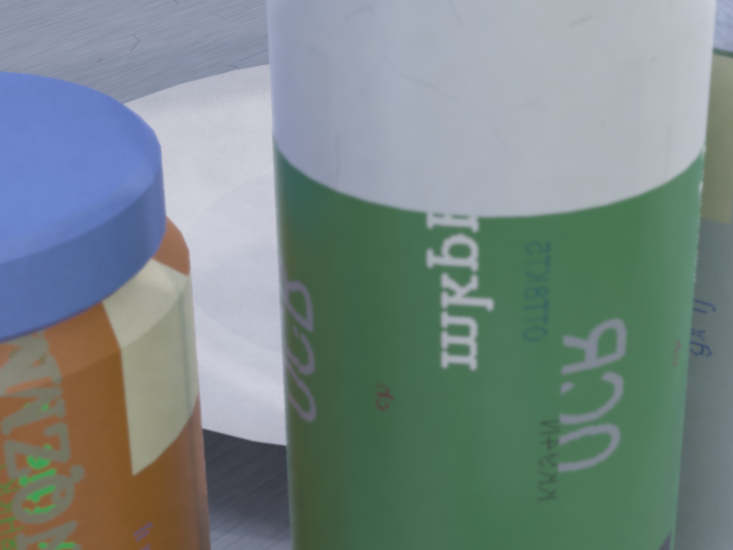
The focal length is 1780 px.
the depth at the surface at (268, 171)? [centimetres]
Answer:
Roughly 50.1 cm
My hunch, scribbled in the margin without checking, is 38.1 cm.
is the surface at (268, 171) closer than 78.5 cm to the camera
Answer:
Yes
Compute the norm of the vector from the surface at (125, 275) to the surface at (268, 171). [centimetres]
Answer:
Roughly 24.8 cm
